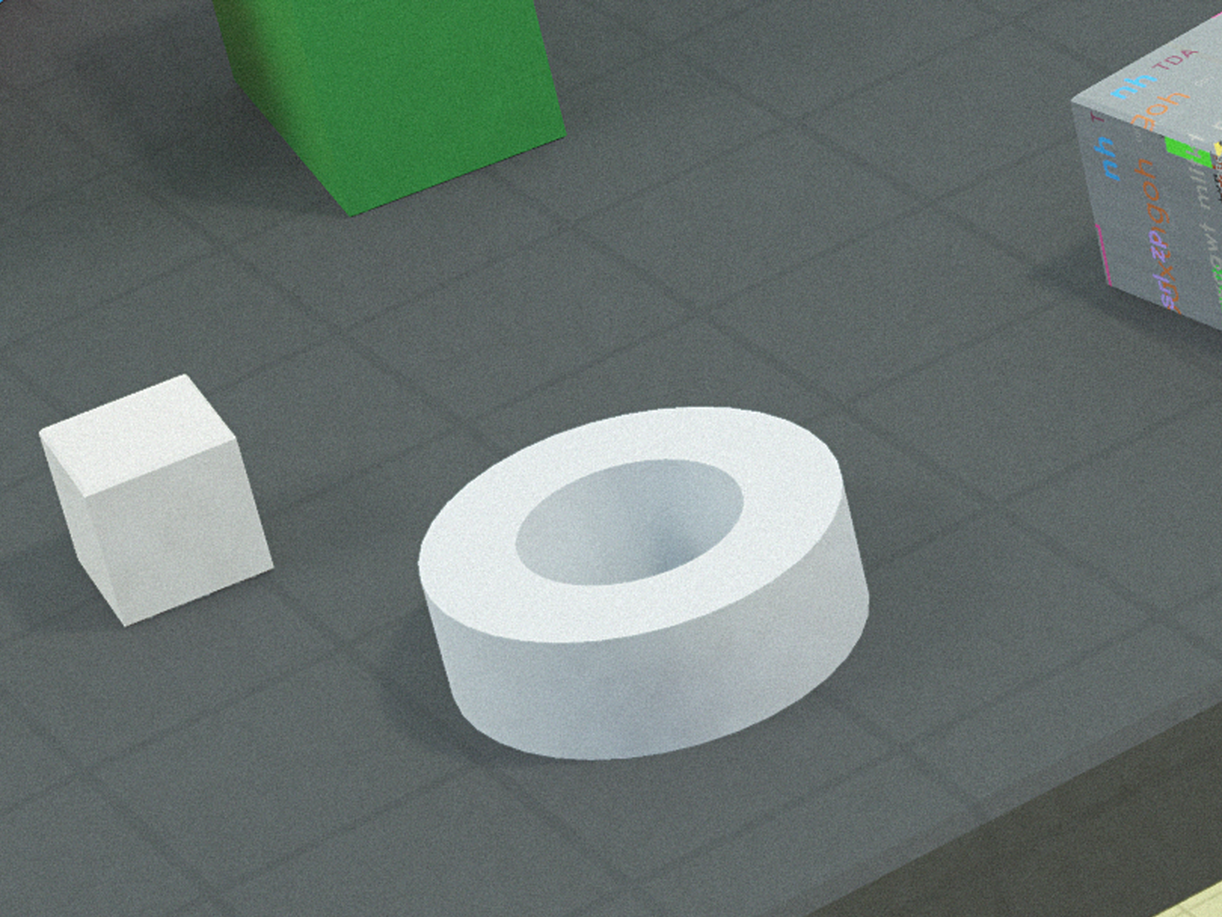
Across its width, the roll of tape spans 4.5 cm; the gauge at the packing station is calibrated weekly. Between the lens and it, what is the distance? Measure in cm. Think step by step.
Real span = 4.5 cm, as given
Edges: (436, 636), (852, 532)
Apparent span = √((852 − 436)² + (636 − 532)²) = 429 px
Focal length ≈ 5820 px
Depth = focal length × real span / apparent span = 5820 × 4.5 / 429 = 61.0 cm
